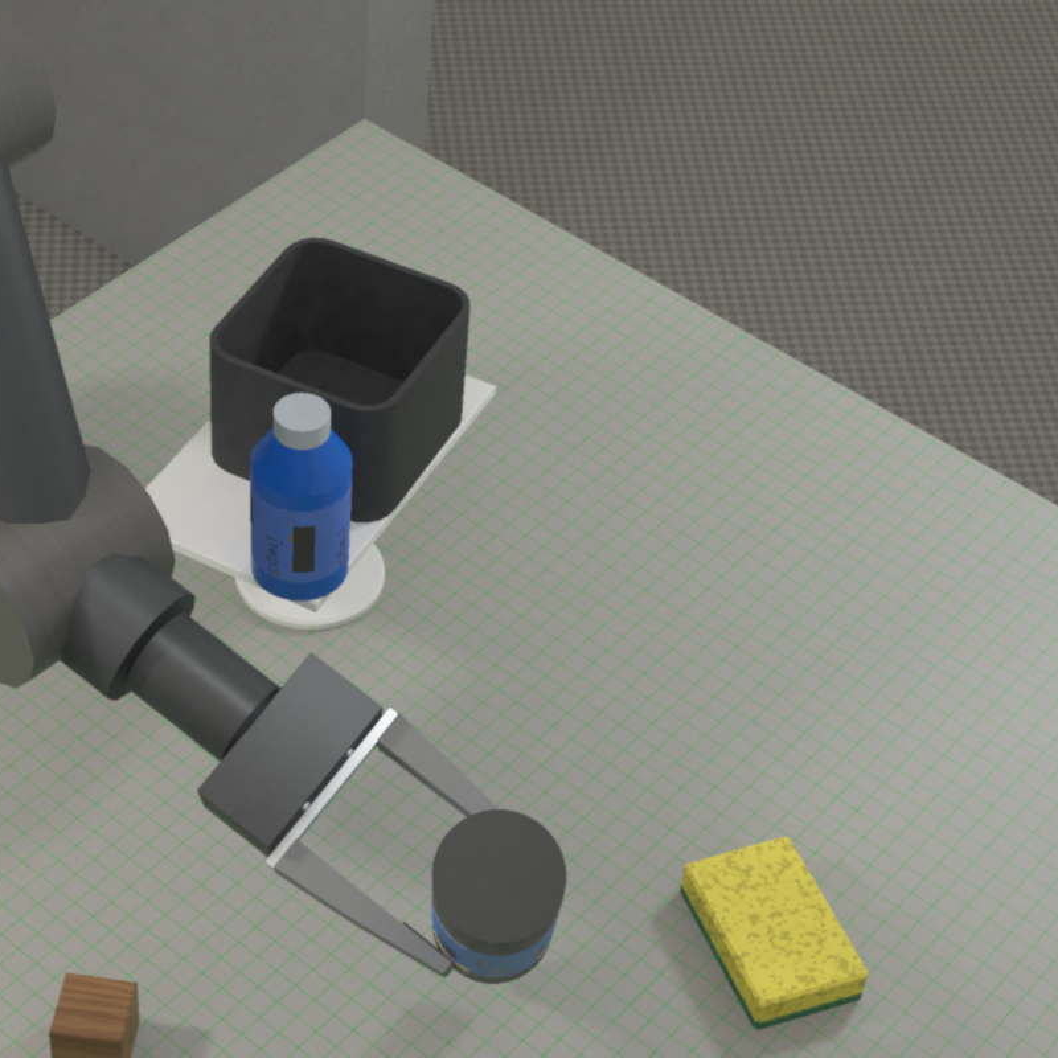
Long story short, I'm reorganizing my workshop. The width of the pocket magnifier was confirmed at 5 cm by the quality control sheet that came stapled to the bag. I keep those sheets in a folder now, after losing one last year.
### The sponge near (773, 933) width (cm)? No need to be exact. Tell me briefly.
Around 7 cm across.

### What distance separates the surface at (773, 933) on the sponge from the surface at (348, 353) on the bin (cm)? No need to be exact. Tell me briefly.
Somewhere around 43 cm.

